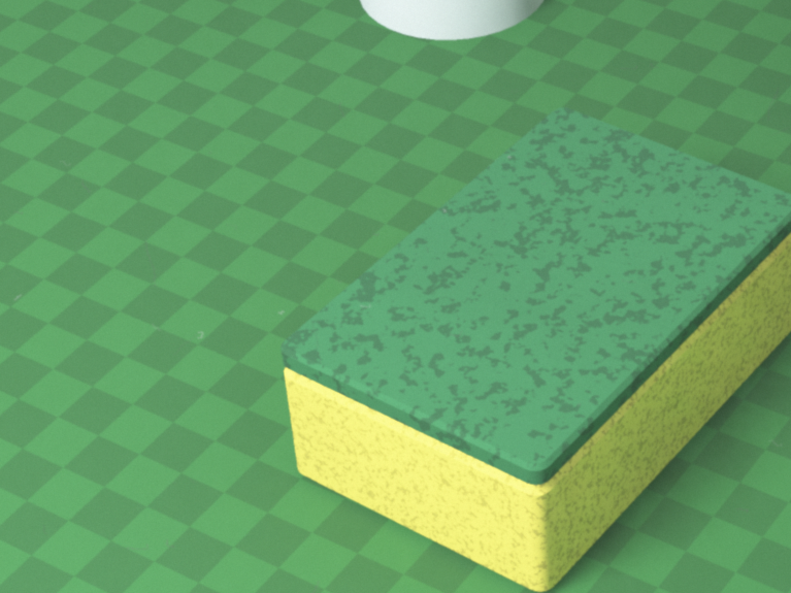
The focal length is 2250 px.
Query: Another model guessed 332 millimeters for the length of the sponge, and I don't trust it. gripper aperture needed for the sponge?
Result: About 78 millimeters.
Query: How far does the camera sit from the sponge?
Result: About 481 millimeters.
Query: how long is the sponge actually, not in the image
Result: About 113 millimeters.
